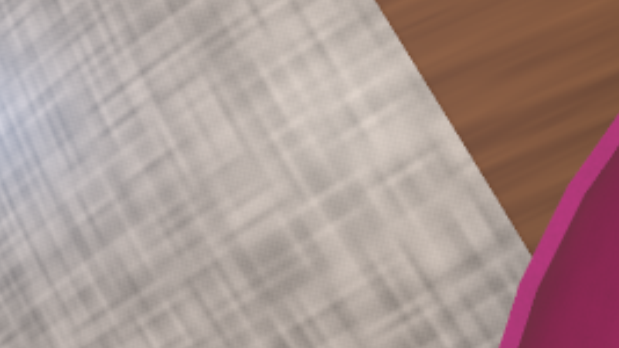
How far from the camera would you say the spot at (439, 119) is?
5.8 in
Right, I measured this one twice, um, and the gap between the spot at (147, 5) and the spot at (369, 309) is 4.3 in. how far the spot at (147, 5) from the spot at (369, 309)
4.3 in
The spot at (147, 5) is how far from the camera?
6.9 in
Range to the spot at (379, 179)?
6.4 in
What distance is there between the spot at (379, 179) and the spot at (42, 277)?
4.4 in
